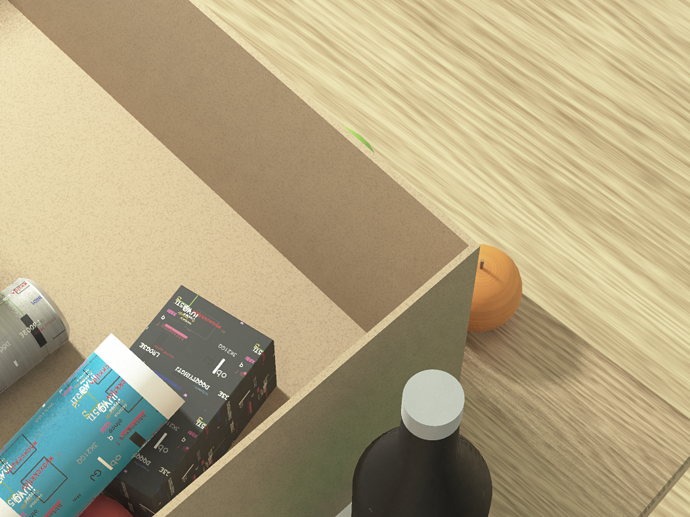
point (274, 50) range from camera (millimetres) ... 2432
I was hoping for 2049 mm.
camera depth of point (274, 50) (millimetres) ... 2432
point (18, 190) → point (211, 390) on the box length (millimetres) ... 253
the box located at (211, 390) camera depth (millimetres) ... 1064
